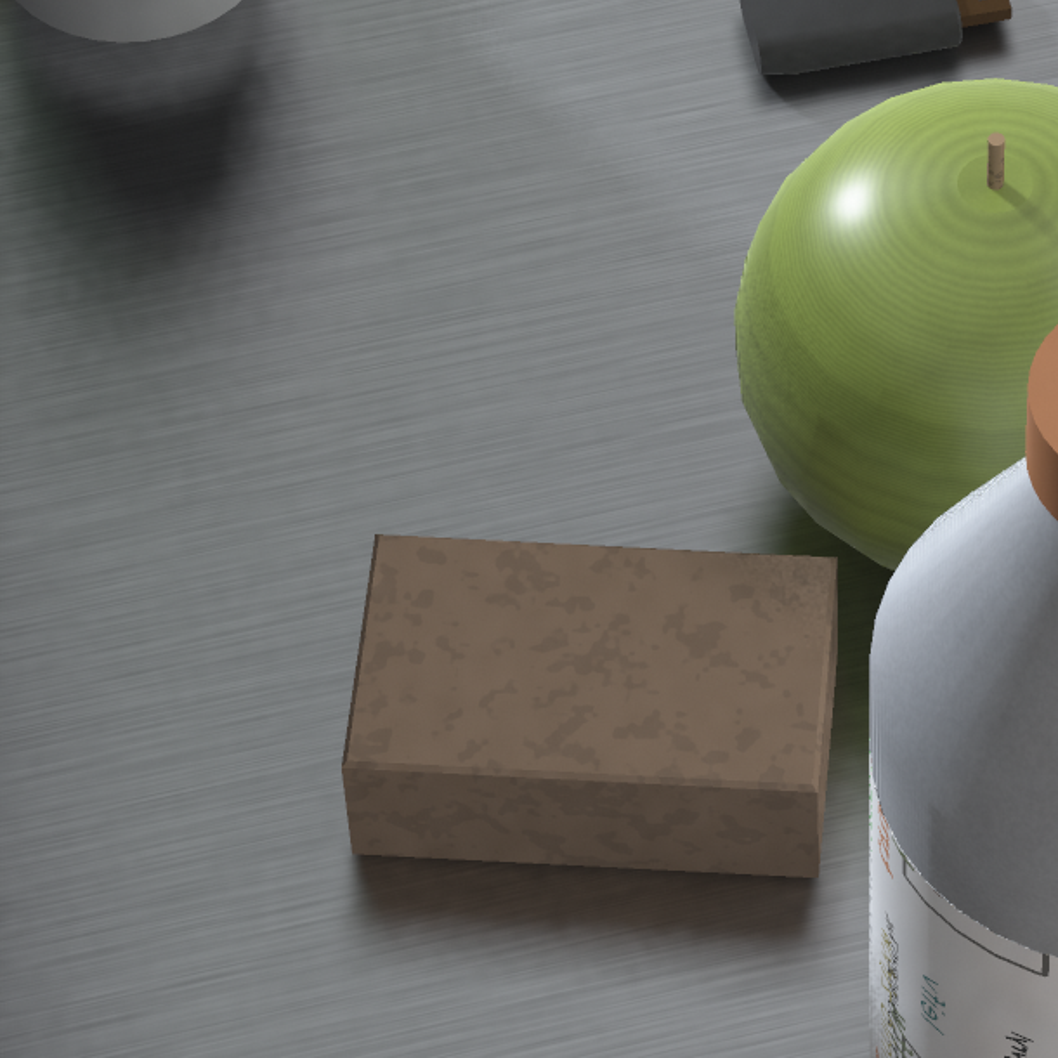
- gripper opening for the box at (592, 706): 4.8 cm
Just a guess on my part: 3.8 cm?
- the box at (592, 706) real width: 4.8 cm
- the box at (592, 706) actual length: 7.1 cm
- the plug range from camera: 98.3 cm
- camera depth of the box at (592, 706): 87.5 cm
